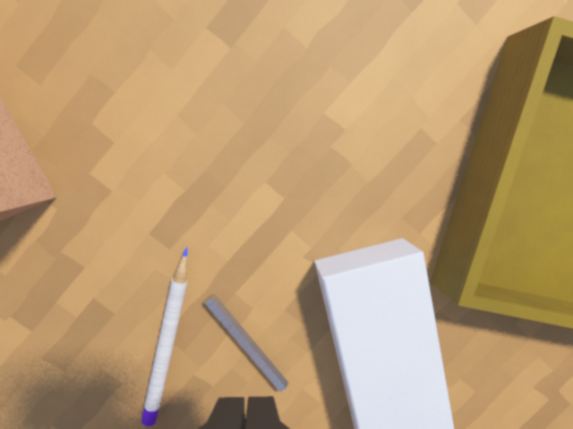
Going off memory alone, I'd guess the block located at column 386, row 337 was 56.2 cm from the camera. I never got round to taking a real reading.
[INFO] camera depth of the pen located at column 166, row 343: 22 cm
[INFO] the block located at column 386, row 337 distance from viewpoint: 20.5 cm
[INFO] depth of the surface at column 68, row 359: 22.8 cm
